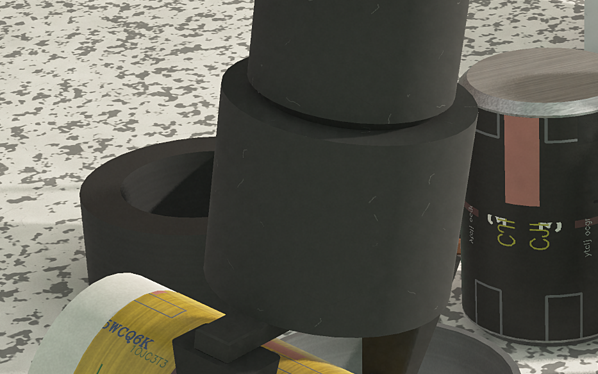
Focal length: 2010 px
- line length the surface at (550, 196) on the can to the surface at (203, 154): 194 mm.
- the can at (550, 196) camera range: 814 mm.
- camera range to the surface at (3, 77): 1192 mm.
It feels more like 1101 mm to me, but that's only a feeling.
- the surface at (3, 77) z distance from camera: 1192 mm.
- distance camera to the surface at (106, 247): 877 mm.
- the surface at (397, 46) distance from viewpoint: 480 mm.
